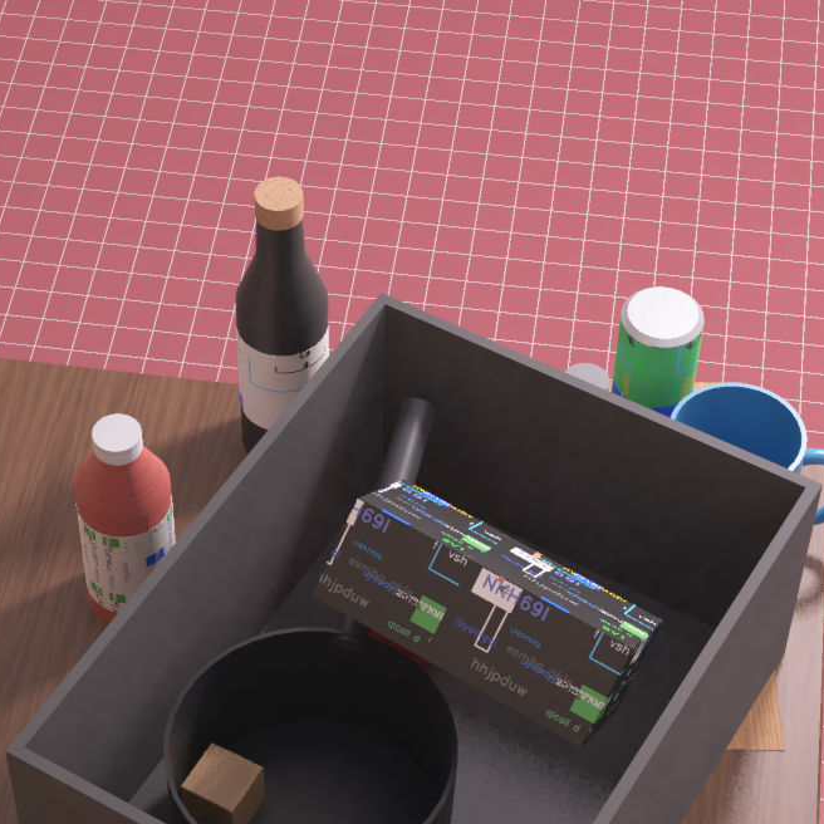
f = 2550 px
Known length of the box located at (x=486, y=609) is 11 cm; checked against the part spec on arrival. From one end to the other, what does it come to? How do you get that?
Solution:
Actual span ≈ 11.0 cm (as stated)
Answer: 11.0 cm
